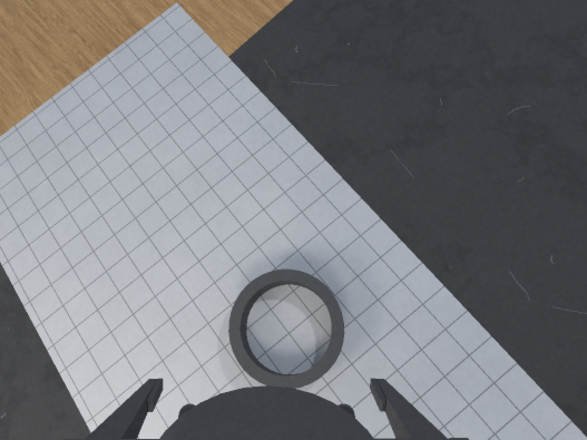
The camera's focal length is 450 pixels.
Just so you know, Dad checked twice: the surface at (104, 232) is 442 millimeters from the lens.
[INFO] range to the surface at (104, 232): 442 millimeters
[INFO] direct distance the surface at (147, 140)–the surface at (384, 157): 243 millimeters
